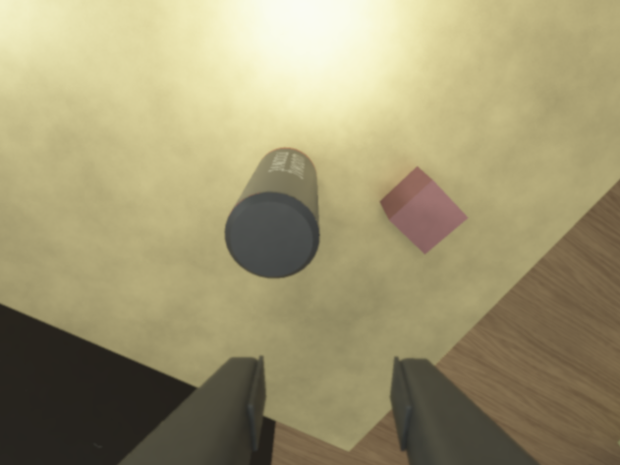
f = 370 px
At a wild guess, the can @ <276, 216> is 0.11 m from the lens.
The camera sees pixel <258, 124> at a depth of 0.31 m.
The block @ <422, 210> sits 0.29 m from the camera.
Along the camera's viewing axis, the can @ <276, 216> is 0.19 m out.
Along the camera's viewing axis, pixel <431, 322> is 0.39 m out.
